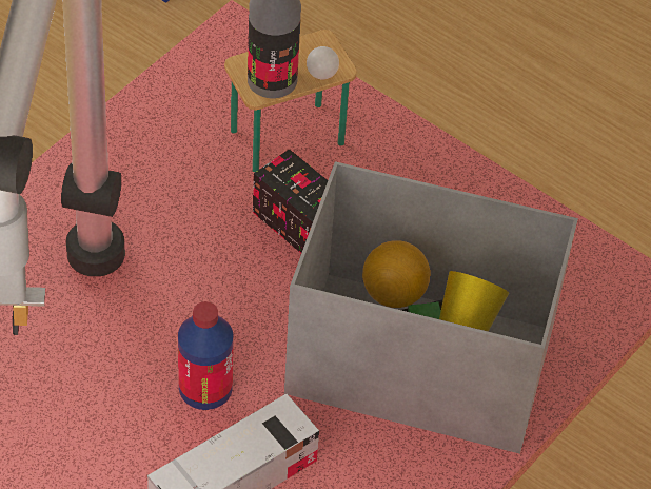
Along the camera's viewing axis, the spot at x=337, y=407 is 2.5 m out.
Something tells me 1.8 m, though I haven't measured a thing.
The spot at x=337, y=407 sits 2.5 m from the camera.
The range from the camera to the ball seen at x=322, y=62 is 2.63 m.
